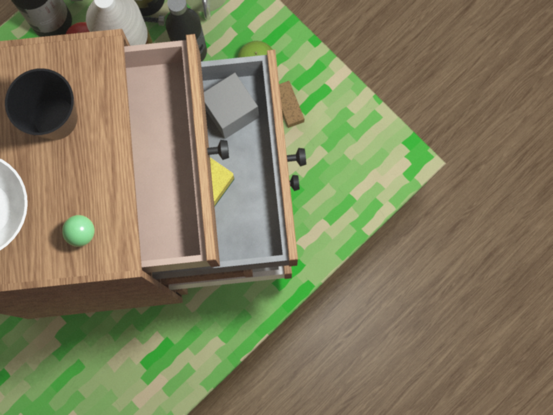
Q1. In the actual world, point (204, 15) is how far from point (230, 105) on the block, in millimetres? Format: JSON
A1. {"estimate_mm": 382}

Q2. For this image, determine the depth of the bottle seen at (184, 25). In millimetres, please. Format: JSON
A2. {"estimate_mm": 1563}

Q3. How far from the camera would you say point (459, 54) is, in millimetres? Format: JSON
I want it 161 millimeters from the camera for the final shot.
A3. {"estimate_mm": 2493}

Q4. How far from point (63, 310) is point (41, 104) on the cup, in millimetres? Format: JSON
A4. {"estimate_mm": 456}

